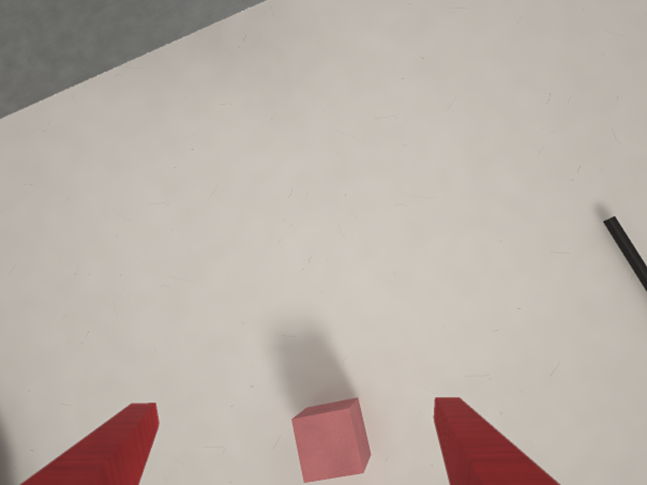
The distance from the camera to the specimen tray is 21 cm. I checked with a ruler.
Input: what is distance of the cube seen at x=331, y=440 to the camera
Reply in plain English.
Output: The z-distance from the camera to the cube seen at x=331, y=440 is 23.5 cm.
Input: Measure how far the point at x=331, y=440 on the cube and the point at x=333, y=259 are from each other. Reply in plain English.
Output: The direct distance between the point at x=331, y=440 on the cube and the point at x=333, y=259 works out to 10.2 cm.
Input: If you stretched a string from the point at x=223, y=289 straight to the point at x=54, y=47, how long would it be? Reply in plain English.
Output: A string stretched from the point at x=223, y=289 to the point at x=54, y=47 would measure 139.7 cm.
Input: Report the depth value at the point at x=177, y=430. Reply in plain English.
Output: The point at x=177, y=430 has a depth from the camera of 28.7 cm.
